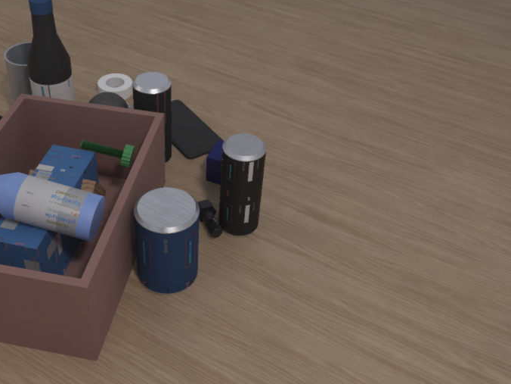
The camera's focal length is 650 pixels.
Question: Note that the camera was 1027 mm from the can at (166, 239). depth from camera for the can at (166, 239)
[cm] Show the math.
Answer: Distance from the camera = 102.7 cm (from the question)
No estimate is needed, so the answer is 102.7 cm.
